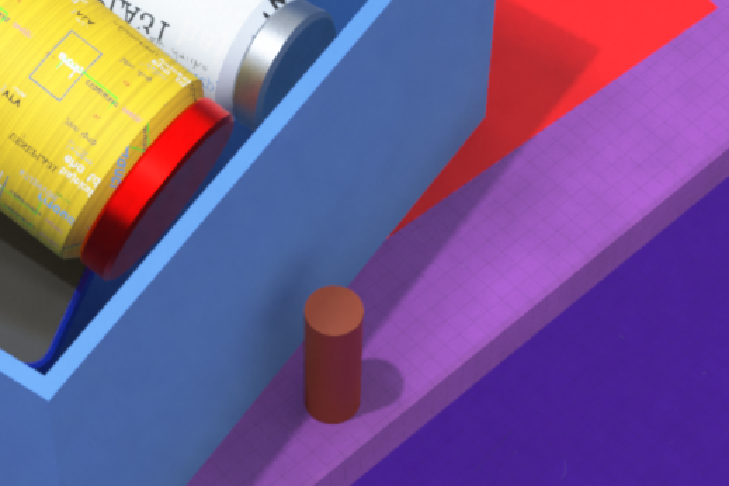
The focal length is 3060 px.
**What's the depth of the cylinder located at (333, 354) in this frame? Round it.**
About 122 cm

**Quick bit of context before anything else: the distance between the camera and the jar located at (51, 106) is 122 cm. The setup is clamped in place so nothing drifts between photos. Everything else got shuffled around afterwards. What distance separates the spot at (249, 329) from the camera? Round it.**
About 130 cm

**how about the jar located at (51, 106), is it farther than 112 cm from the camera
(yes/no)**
Yes

